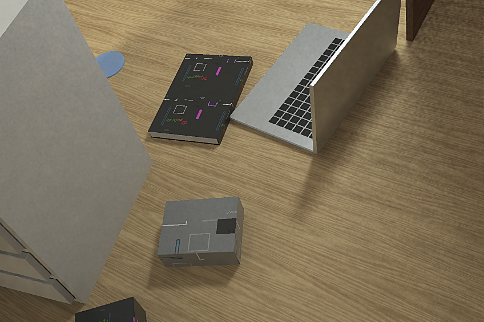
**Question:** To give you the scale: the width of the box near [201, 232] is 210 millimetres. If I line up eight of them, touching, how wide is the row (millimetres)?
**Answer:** 1680

